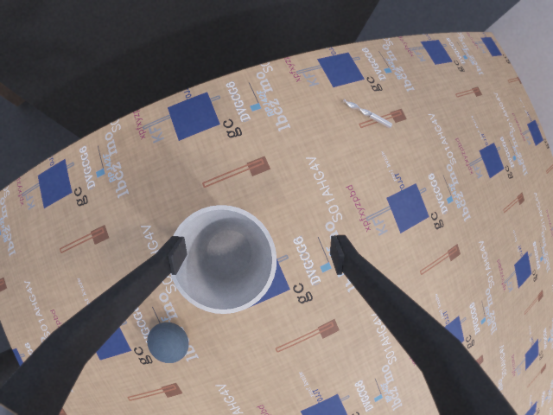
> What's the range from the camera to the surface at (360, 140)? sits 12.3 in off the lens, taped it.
12.3 in
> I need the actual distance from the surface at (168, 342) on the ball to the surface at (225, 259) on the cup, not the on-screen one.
4 in
